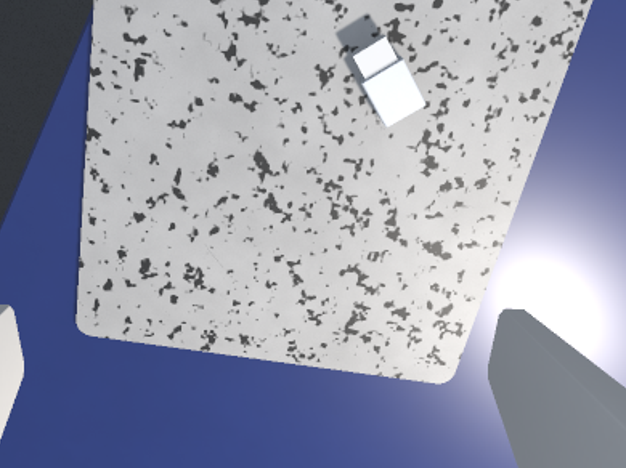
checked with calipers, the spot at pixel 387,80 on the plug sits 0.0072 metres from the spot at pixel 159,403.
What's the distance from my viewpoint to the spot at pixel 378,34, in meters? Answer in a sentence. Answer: It's 0.37 metres away.
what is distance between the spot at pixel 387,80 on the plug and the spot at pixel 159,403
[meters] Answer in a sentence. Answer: Roughly 0.28 metres. The 0.0072 metres figure must have the wrong number or unit.
